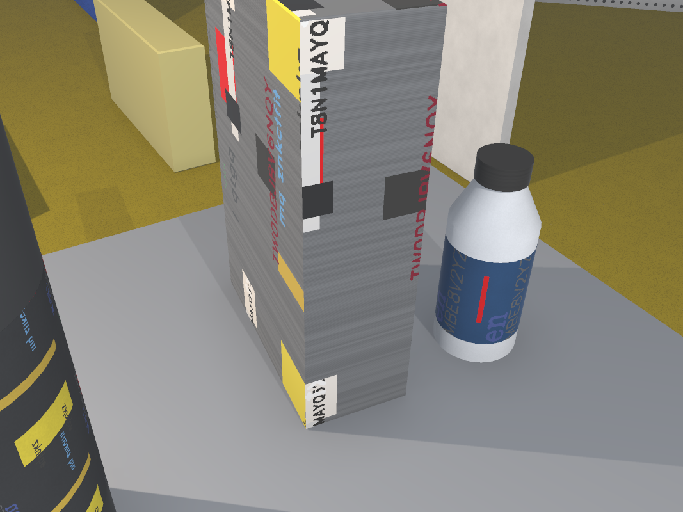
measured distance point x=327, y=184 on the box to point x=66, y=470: 146 millimetres
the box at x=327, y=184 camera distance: 287 millimetres
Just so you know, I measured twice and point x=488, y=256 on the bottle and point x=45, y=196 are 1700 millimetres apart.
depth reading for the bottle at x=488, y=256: 396 millimetres
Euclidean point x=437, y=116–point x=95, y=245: 1575 millimetres
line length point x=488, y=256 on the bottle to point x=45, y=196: 1700 millimetres
